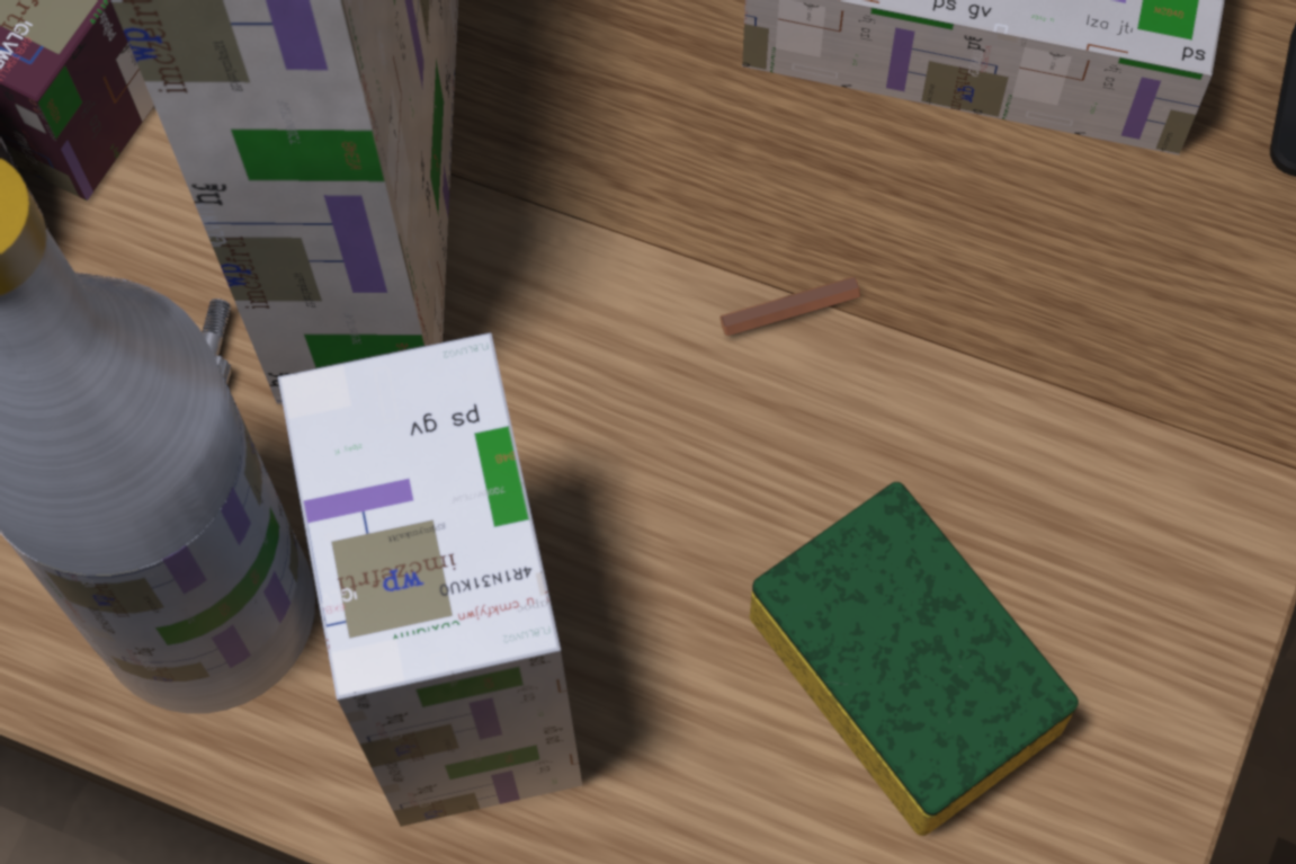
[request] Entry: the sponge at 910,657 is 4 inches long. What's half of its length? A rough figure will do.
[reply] 2 inches
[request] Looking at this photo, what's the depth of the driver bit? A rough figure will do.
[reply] 35 inches
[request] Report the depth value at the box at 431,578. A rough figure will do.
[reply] 27 inches
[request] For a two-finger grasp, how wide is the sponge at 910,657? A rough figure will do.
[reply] 3 inches
